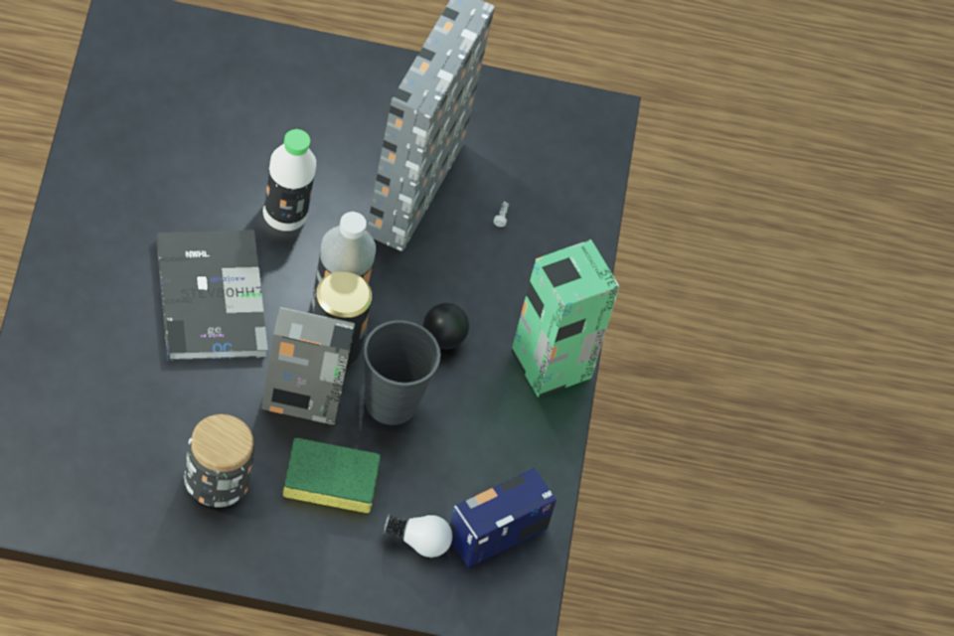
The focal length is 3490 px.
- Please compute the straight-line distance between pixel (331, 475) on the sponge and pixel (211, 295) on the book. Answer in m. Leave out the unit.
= 0.29
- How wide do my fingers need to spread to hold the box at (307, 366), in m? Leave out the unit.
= 0.09
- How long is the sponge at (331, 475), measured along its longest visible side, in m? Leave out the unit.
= 0.1
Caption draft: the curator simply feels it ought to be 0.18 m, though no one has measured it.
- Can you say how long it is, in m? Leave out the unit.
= 0.1
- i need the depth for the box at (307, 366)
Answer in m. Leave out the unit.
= 4.11
